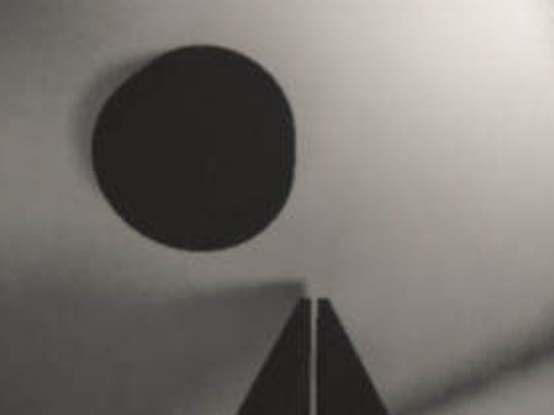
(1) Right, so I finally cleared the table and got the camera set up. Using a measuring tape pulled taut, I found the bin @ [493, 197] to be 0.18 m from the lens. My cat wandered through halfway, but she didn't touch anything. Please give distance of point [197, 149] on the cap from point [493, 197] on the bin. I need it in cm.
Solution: I get 9.5 centimeters.
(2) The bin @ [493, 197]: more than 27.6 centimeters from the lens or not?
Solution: No.
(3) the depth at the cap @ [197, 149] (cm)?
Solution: Depth: 14.9 centimeters.
